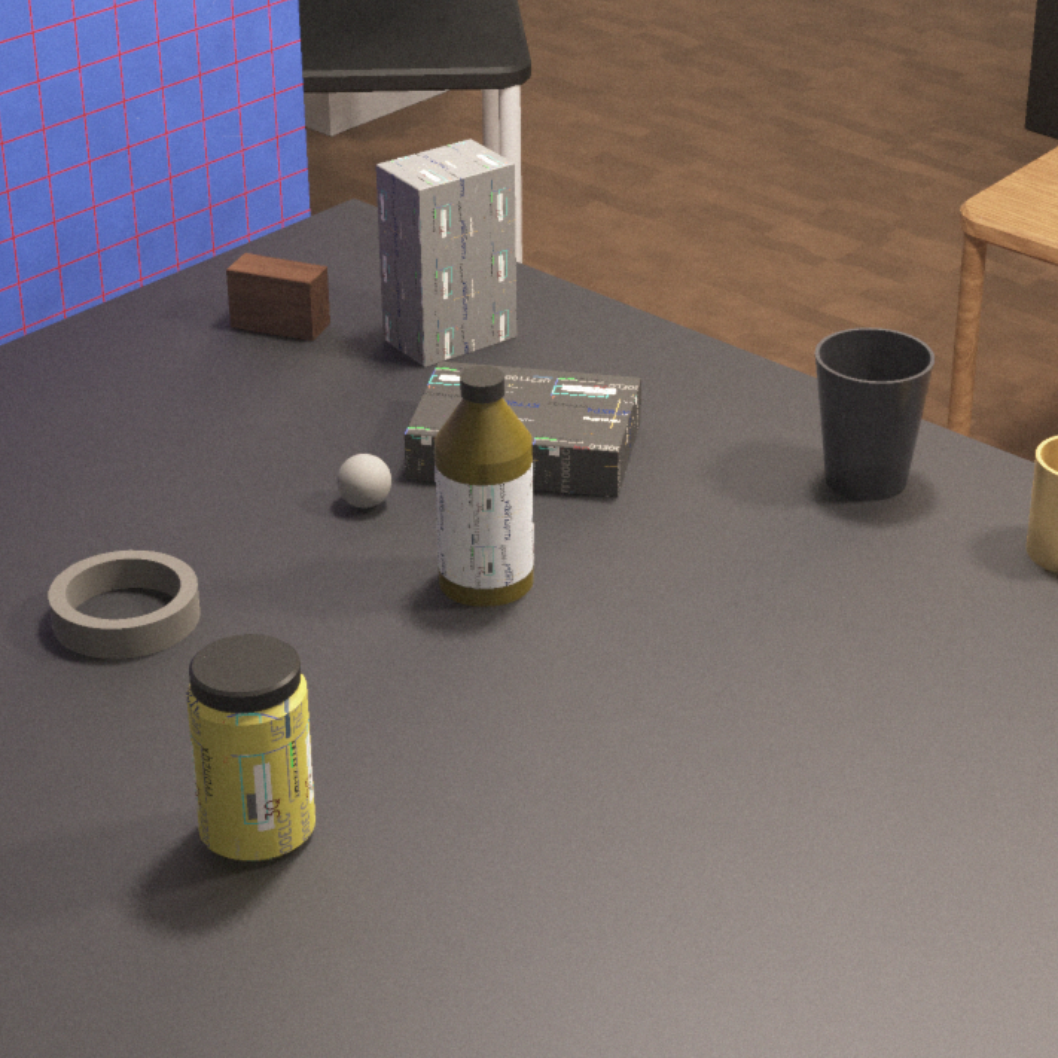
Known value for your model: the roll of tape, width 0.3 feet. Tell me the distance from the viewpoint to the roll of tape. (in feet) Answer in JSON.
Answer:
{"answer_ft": 5.1}
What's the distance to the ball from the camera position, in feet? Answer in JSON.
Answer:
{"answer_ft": 5.6}
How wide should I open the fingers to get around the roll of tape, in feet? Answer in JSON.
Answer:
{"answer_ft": 0.3}
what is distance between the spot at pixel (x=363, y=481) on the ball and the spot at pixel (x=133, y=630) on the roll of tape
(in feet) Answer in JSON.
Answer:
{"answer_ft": 0.7}
